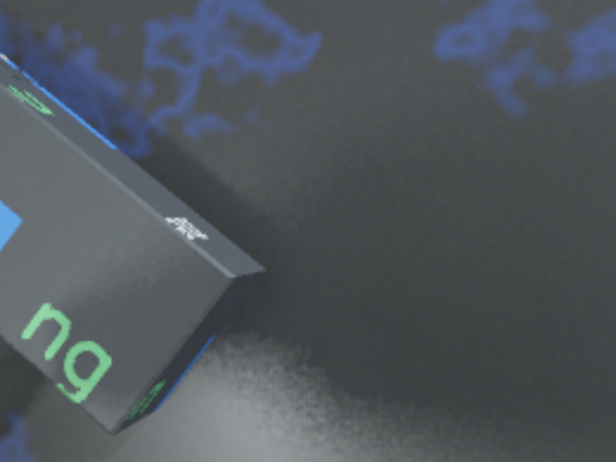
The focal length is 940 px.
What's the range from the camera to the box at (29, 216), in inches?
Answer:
7.1
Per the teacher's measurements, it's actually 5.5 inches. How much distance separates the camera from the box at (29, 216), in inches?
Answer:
5.5
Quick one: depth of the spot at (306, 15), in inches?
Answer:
6.2
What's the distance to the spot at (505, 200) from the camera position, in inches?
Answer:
6
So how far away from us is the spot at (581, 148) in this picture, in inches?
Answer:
5.9
